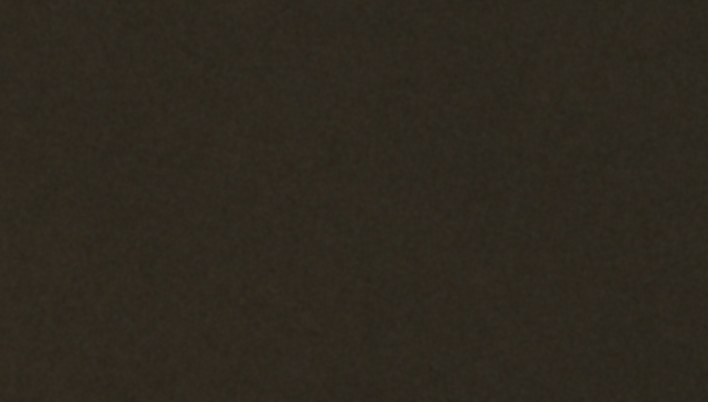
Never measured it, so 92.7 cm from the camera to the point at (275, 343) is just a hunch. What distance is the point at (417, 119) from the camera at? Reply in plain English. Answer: Its depth is about 52.8 cm.
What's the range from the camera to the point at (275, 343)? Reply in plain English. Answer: Maybe 55.5 cm.
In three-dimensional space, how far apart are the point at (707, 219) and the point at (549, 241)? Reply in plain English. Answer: Estimated: 3.7 cm.
